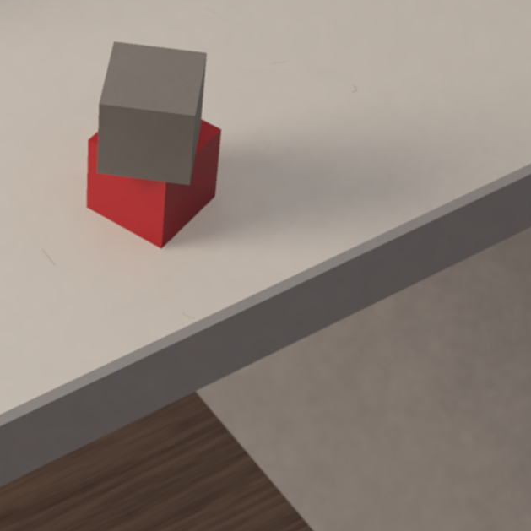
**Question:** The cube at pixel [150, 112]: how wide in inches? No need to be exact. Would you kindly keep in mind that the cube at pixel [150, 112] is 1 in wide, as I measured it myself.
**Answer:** 1 in

